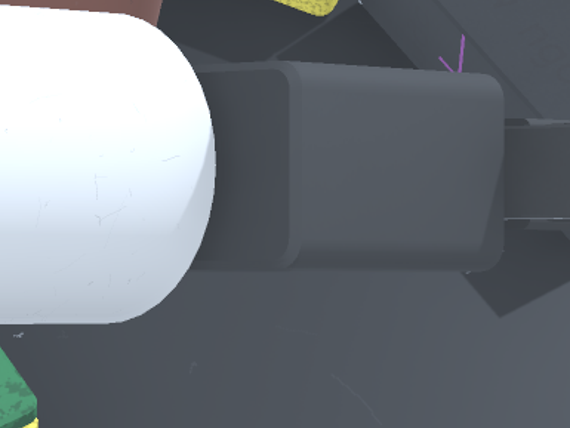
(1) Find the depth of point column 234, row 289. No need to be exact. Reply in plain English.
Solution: The depth at point column 234, row 289 is 91 cm.
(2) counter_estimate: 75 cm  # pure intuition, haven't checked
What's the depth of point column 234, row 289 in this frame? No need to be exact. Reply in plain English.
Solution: In camera coordinates, point column 234, row 289 has a depth of 91 cm.
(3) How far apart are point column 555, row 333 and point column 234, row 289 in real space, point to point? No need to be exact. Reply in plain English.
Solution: A string stretched from point column 555, row 333 to point column 234, row 289 would measure 7 cm.
